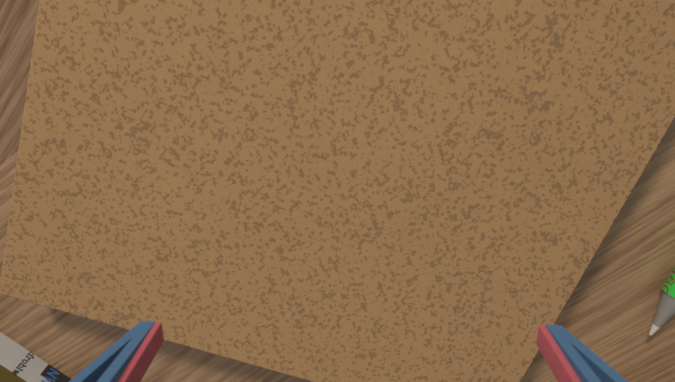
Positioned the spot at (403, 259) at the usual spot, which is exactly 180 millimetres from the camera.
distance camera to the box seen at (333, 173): 169 millimetres
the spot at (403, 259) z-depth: 180 millimetres
